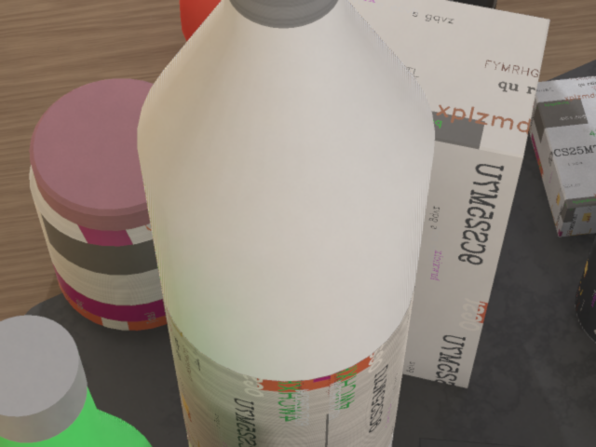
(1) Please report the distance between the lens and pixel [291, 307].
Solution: 39.5 cm
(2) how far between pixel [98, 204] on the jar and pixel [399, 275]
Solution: 17.1 cm
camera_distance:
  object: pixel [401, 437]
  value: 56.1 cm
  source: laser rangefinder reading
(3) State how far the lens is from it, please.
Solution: 56.1 cm
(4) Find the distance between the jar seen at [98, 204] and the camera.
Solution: 51.1 cm
